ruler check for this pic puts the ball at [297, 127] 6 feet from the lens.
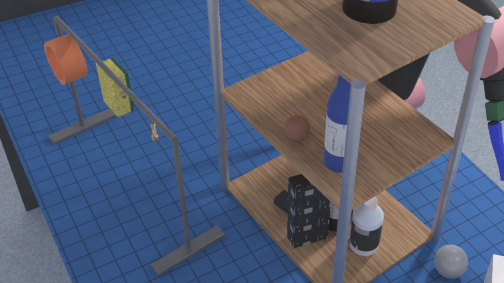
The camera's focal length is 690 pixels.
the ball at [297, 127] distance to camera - 6 feet
